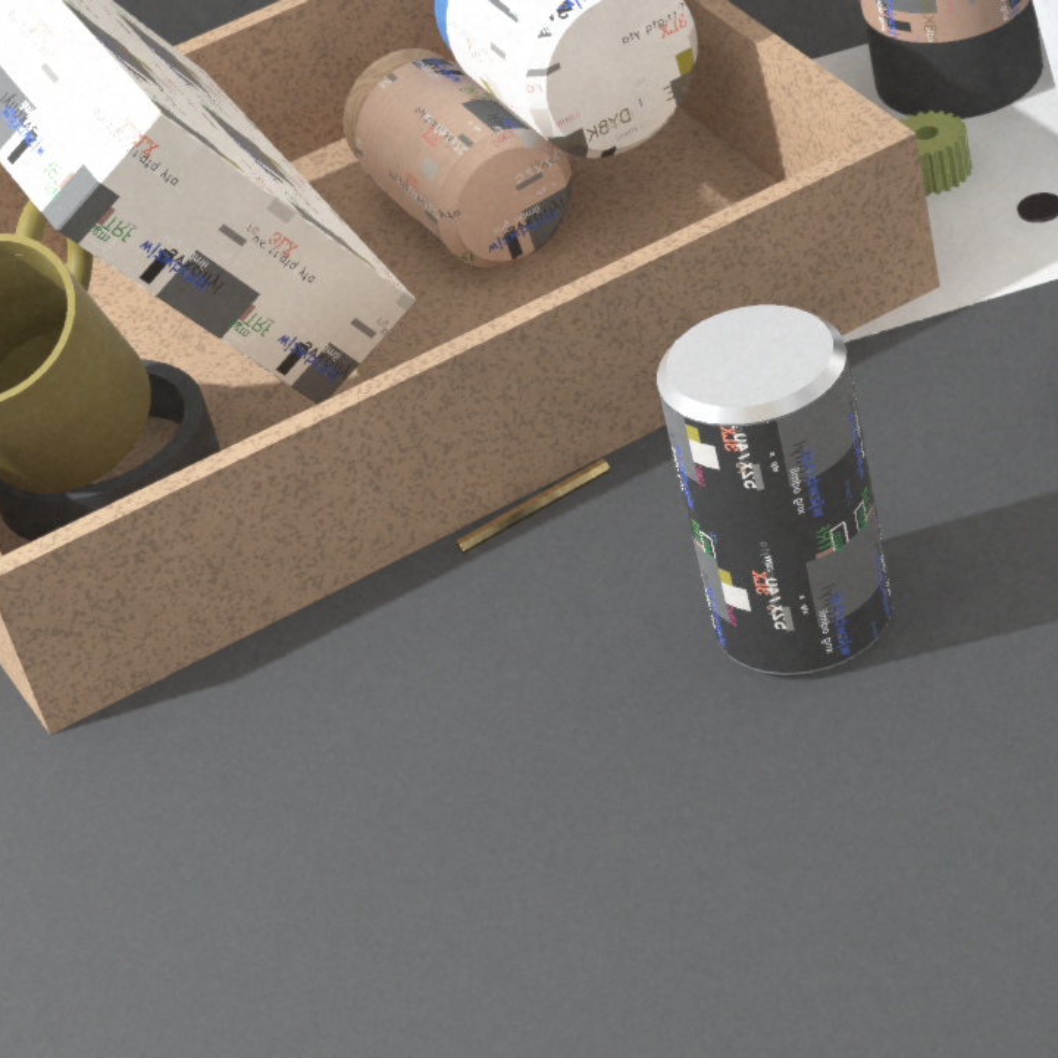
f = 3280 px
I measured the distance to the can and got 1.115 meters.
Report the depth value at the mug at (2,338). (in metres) 1.296
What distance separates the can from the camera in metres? 1.115
